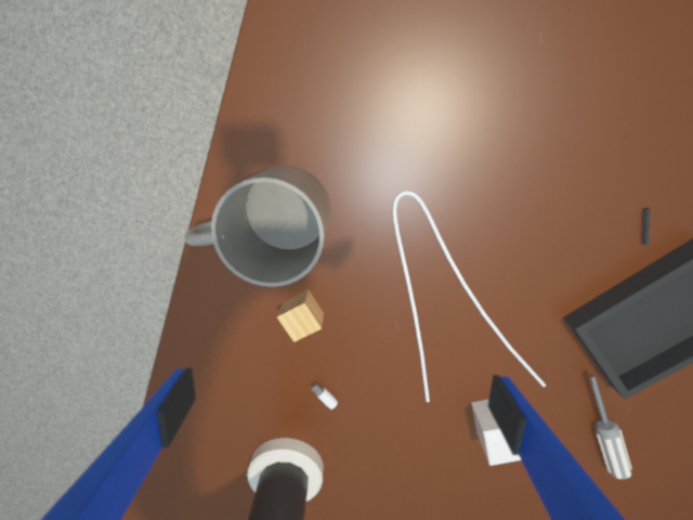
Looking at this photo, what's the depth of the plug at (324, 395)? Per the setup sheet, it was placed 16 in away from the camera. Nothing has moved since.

16 in.

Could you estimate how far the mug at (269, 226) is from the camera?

~13.9 in.

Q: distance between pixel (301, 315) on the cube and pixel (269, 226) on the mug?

~3.5 in.

